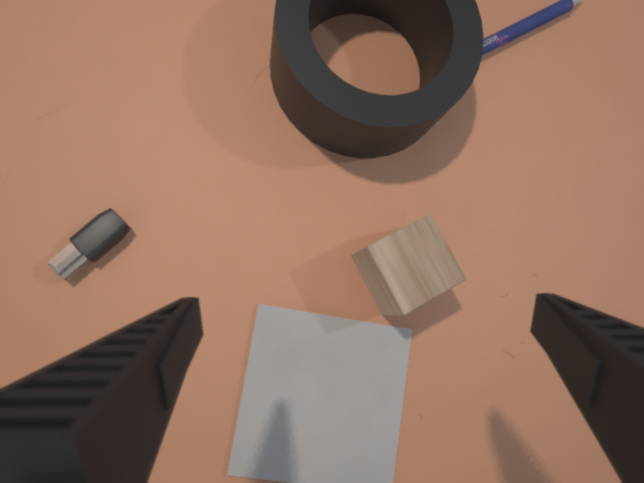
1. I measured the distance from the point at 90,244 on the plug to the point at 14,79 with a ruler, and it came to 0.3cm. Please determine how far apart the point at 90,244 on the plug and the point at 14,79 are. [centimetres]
It looks closer to 10.2cm, so I'd double-check that 0.3cm.
